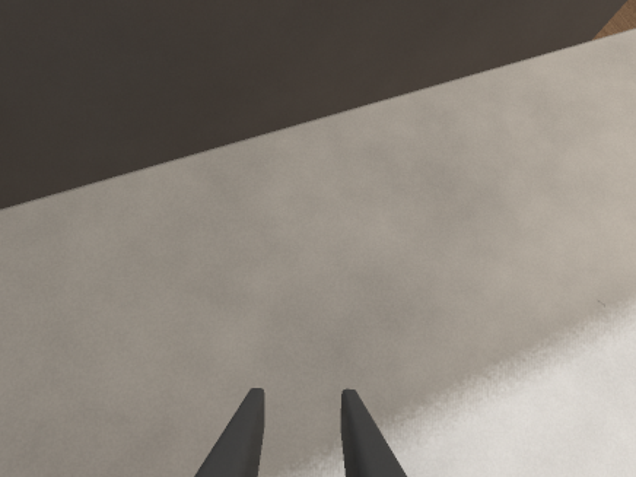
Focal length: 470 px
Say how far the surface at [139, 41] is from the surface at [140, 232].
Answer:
11.2 centimetres
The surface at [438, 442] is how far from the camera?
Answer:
14.5 centimetres
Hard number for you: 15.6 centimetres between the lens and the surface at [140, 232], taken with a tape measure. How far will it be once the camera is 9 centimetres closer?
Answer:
6.6 centimetres
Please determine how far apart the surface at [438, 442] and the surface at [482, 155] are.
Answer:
11.1 centimetres
